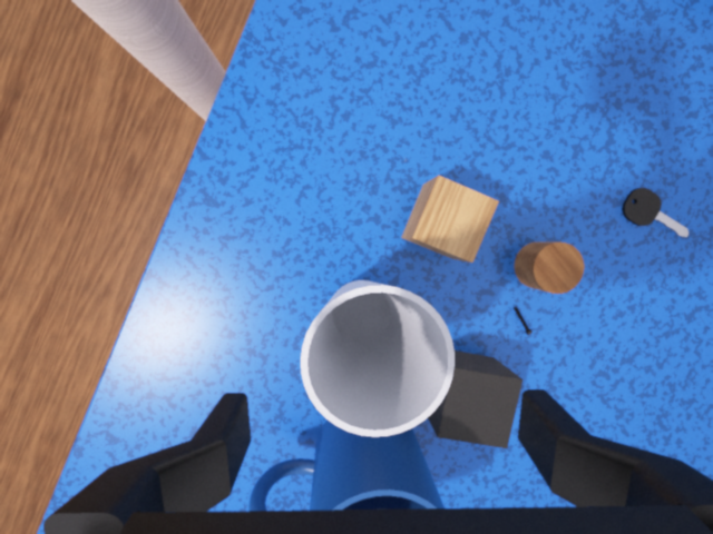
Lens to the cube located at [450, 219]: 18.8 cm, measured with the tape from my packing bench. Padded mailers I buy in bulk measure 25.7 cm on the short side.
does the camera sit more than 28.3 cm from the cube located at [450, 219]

No.

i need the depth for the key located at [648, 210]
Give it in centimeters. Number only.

22.5

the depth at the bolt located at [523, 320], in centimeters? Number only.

22.5

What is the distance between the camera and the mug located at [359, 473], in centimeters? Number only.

15.9

